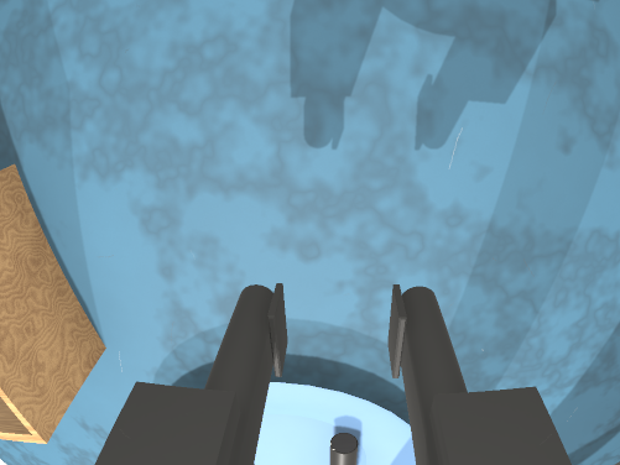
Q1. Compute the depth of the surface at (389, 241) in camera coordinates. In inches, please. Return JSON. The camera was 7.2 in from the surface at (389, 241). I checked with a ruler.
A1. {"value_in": 7.2}

